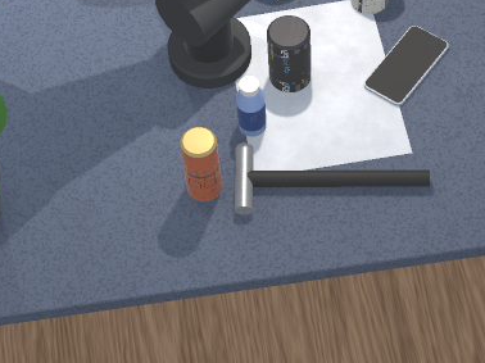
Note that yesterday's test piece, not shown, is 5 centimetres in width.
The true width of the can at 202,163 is 5 centimetres.
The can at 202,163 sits 214 centimetres from the camera.
